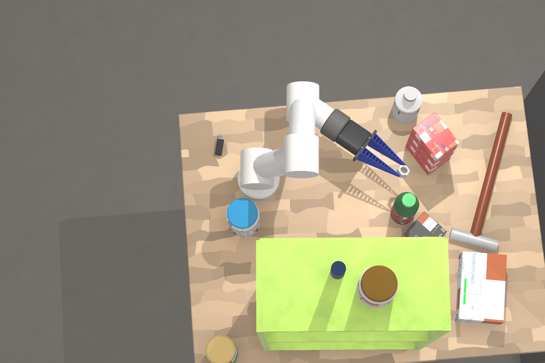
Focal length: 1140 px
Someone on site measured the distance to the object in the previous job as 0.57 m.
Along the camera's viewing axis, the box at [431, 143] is 2.52 m out.
